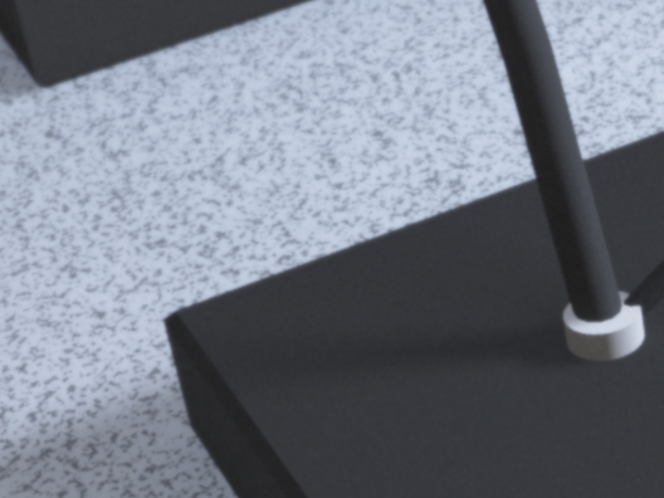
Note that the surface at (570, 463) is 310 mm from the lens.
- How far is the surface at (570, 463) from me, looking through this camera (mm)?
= 310
